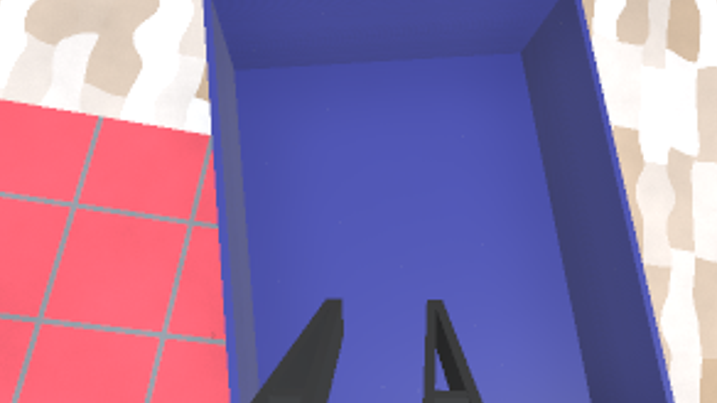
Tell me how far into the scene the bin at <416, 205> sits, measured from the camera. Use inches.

11.3 inches

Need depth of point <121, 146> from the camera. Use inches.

11.4 inches

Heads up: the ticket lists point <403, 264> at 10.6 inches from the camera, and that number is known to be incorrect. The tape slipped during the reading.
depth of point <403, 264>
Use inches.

11.1 inches

